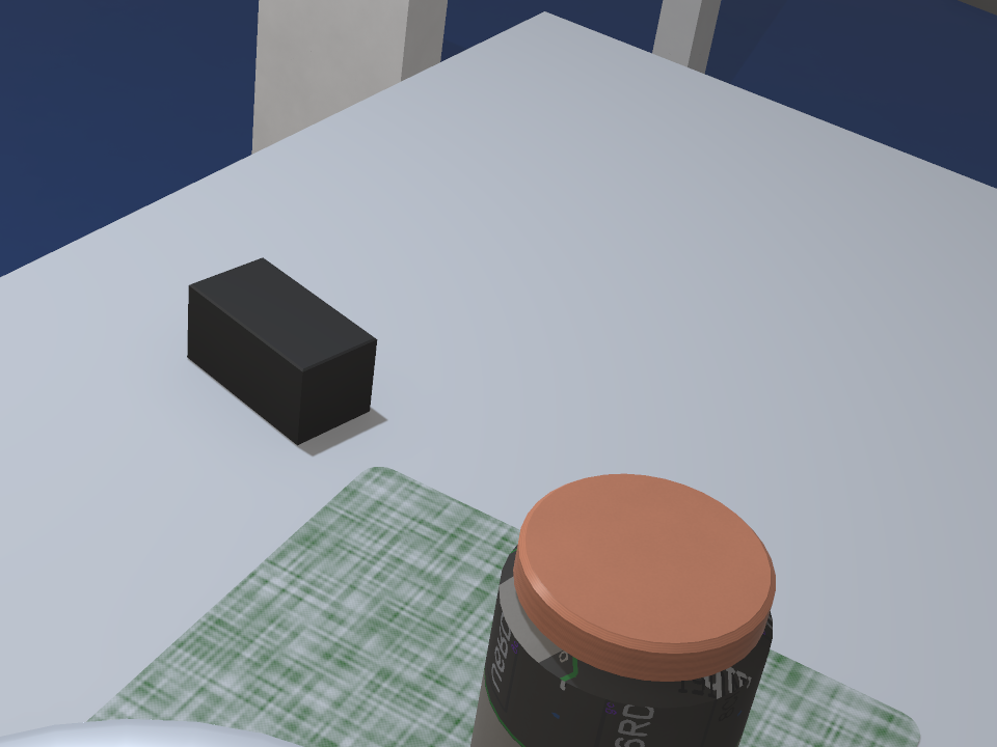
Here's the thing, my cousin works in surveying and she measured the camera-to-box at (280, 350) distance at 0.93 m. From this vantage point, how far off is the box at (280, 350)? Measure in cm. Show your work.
Distance from the camera ≈ 93.0 cm (from the question)
No estimate is needed, so the answer is 93.0 cm.
